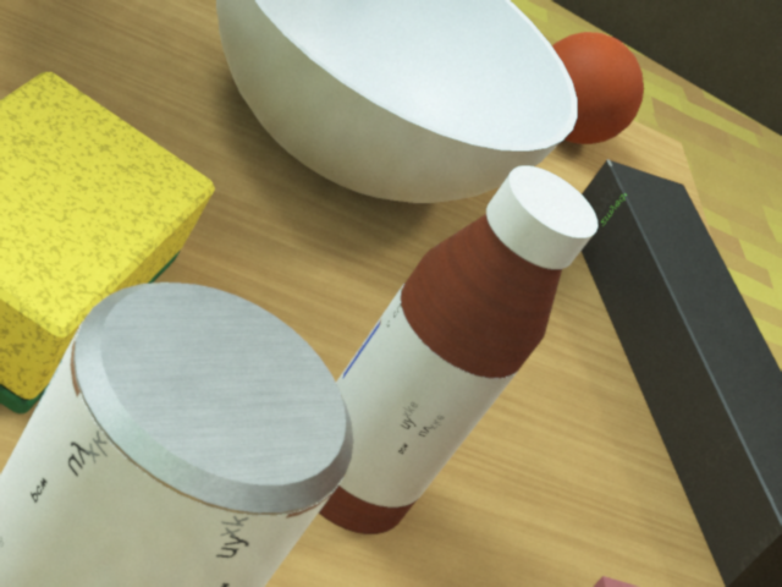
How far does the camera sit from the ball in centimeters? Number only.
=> 74.5
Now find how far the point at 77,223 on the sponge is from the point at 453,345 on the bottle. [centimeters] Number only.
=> 12.7
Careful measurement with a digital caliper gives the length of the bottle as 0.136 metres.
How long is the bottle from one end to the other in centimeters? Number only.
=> 13.6
